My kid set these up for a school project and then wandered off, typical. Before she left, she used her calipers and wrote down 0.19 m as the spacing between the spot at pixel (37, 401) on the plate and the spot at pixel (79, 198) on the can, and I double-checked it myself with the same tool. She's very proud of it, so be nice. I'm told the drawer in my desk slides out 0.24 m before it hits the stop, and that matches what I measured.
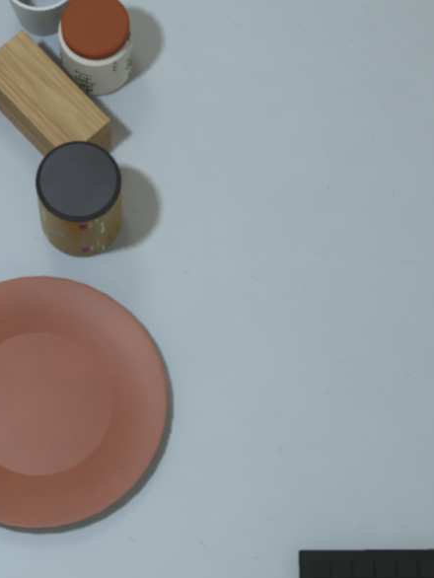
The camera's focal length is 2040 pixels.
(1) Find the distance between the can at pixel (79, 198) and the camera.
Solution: 1.74 m.
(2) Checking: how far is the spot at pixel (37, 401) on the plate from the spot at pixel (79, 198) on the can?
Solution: 0.19 m.
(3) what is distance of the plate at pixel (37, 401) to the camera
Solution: 1.79 m.
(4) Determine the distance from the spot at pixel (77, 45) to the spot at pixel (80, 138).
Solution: 0.08 m.
